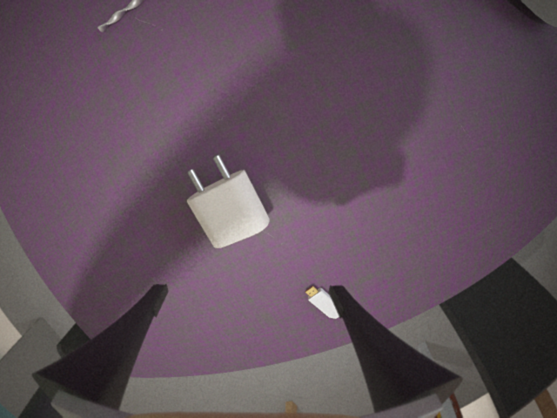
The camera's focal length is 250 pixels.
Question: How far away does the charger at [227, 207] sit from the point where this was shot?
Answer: About 140mm.

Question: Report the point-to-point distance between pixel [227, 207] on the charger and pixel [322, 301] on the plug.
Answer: About 109mm.

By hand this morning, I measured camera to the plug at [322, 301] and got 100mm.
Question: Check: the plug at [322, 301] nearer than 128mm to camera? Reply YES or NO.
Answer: YES.

